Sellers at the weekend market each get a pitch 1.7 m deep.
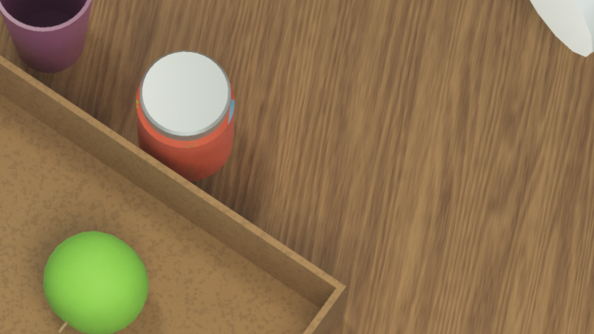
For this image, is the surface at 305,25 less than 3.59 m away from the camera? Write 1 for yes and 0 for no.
1
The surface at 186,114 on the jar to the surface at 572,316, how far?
0.33 m or so.
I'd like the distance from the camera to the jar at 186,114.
Roughly 2.72 m from the viewpoint.
